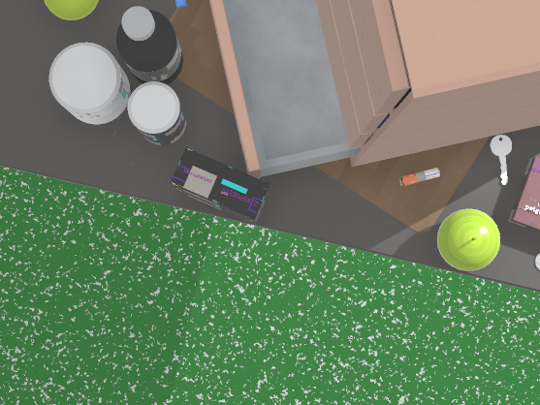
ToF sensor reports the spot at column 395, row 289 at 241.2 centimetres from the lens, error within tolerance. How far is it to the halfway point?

120.6 centimetres

